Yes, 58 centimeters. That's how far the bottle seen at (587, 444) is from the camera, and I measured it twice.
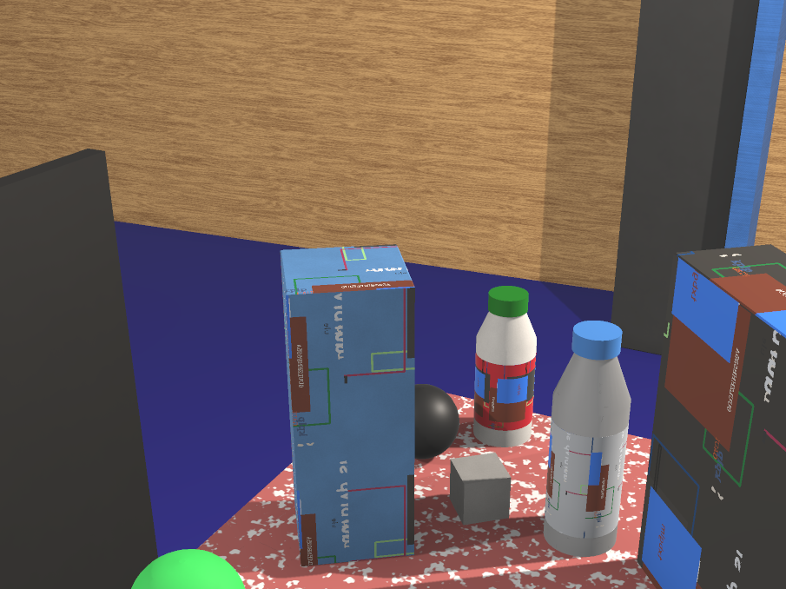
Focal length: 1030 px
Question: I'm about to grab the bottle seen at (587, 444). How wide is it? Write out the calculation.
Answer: Distance from the camera ≈ 58.0 cm, as given
Edges: (549, 435), (626, 441)
Span in pixels = √((626 − 549)² + (441 − 435)²) = 77 px
True span = distance from the camera × span in pixels ÷ focal length = 58.0 × 77 ÷ 1030 = 4.3 cm
